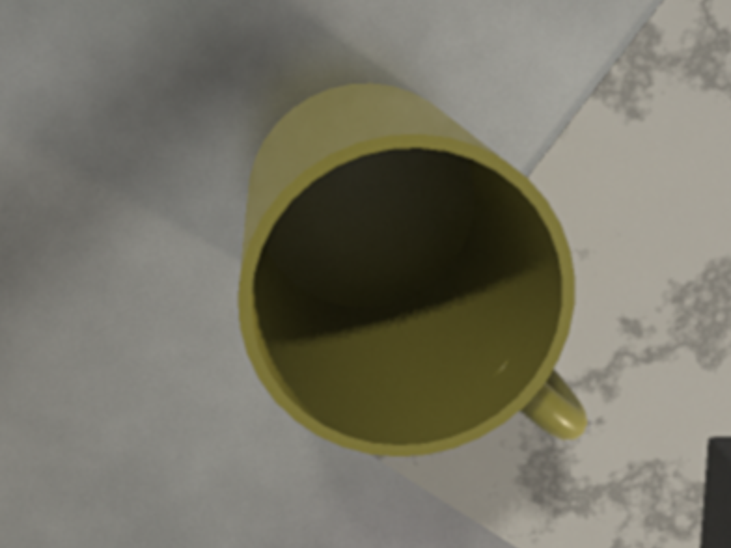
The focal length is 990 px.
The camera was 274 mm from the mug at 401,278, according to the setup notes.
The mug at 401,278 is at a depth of 274 mm.
